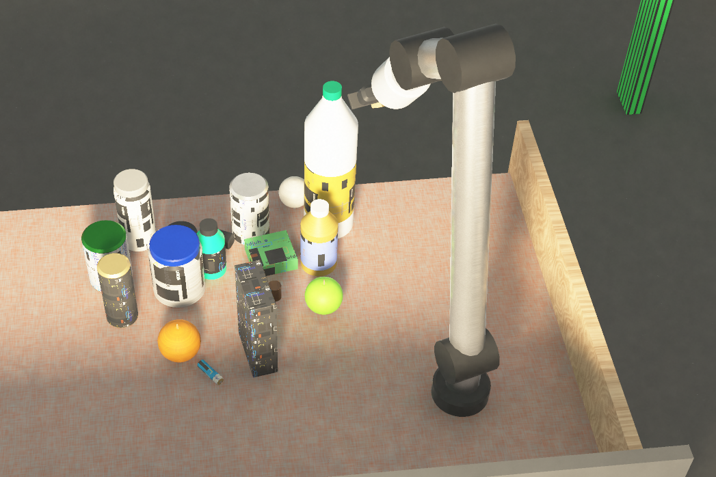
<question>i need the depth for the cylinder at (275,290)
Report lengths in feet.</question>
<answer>6.5 feet.</answer>
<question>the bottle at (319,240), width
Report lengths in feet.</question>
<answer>0.2 feet.</answer>
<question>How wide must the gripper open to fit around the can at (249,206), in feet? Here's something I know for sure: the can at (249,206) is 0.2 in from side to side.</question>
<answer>I think there's been a mix-up: it looks like 0.2 feet, not 0.2 in.</answer>
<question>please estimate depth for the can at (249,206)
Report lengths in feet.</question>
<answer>6.6 feet.</answer>
